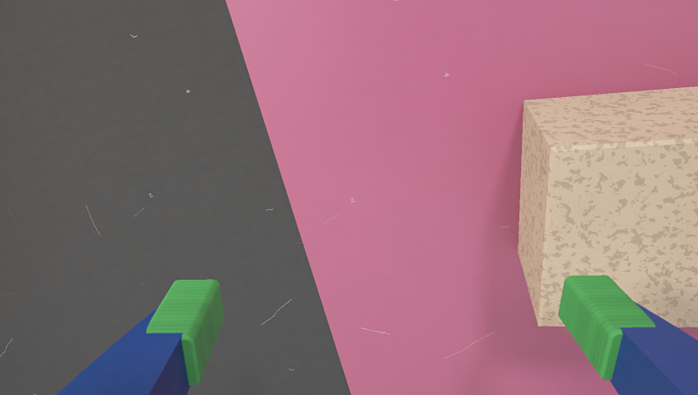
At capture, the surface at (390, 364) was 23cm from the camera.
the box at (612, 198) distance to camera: 13cm.
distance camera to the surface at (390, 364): 23cm.
